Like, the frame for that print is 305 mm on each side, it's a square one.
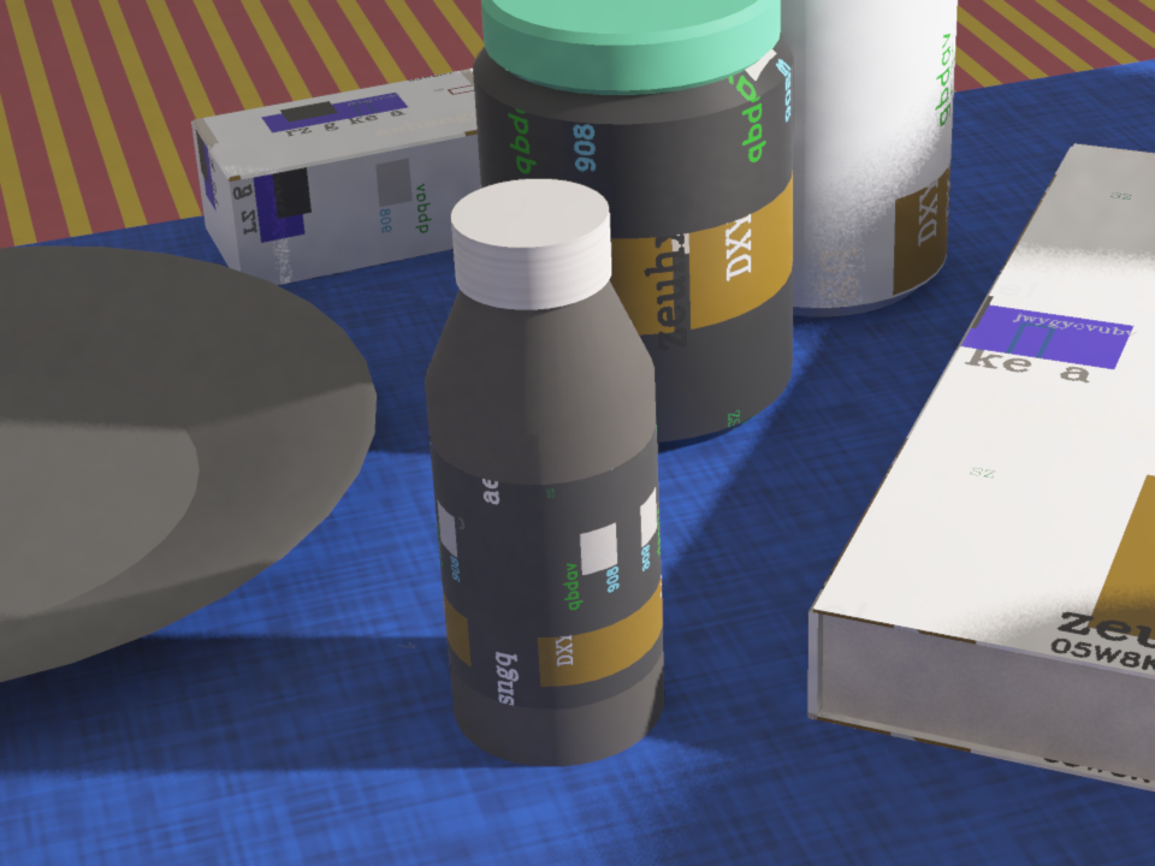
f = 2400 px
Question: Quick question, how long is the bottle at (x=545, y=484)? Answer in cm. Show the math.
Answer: Depth: about 47.9 cm
Opposite edges: (530, 179), (558, 765)
Apparent size = sqrt((558 - 530)^2 + (765 - 179)^2) = 587 px
True size = depth * apparent size / focal length = 47.9 * 587 / 2400 = 11.7 cm
